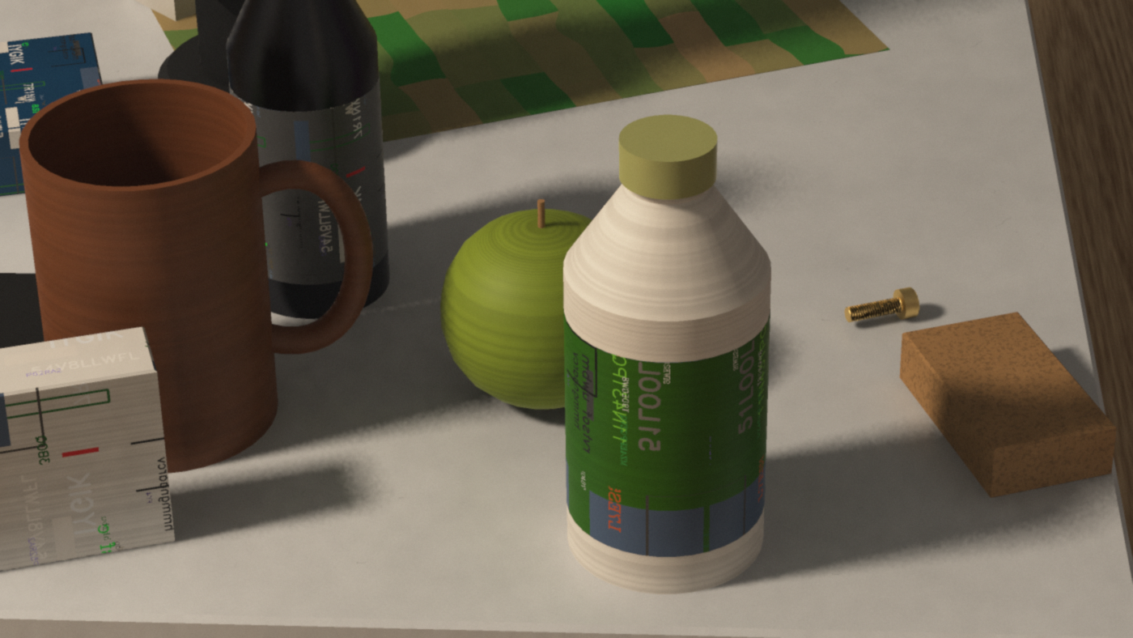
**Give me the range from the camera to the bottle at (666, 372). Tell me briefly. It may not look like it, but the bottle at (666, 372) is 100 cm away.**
From what you told me, 100 cm.

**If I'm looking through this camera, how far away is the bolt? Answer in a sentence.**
It's 121 cm away.

